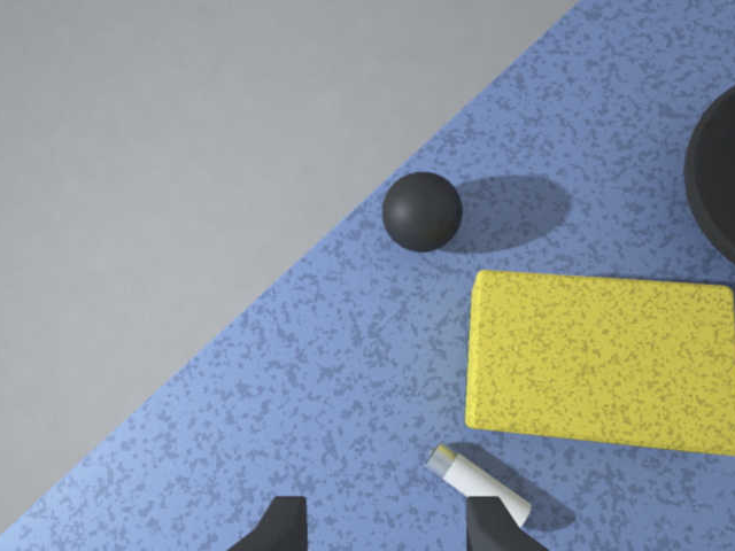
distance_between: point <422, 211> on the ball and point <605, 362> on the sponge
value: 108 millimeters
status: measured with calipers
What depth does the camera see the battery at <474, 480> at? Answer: 249 millimeters
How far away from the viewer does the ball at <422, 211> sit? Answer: 261 millimeters
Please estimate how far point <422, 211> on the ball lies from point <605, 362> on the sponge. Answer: 108 millimeters
